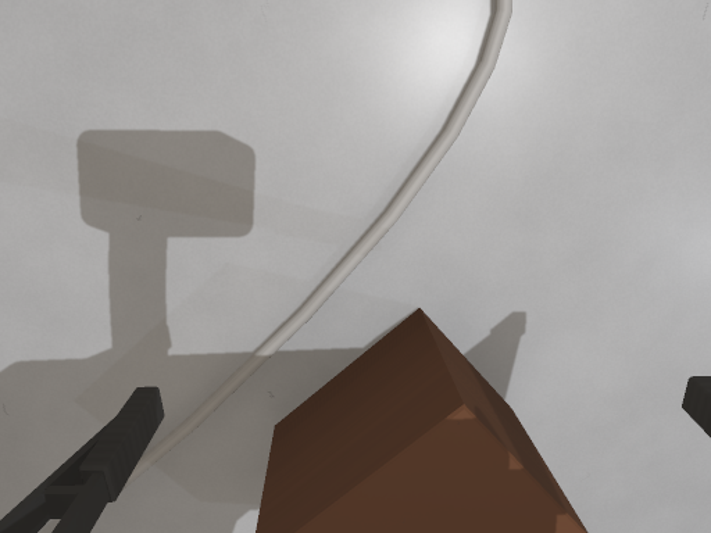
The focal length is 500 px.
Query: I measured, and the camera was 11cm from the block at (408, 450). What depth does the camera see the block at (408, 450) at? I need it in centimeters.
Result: The answer is 11 cm.
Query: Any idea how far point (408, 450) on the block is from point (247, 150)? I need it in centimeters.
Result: I get 9.3 cm.
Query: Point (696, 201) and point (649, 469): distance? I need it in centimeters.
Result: Straight line: 10.1 cm.
